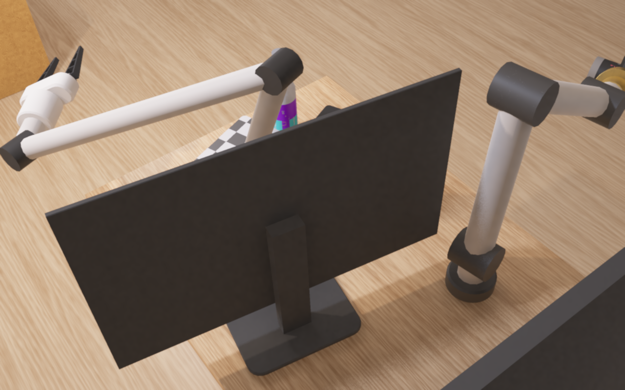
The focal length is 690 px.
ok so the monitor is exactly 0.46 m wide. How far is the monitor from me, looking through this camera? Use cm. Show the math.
Actual span = 46.0 cm (your figure)
Edges: (93, 315), (443, 192)
Span in pixels = √((443 − 93)² + (315 − 192)²) = 371 px
Distance from the camera = focal length × actual span ÷ span in pixels = 690 × 46.0 ÷ 371 = 85.6 cm
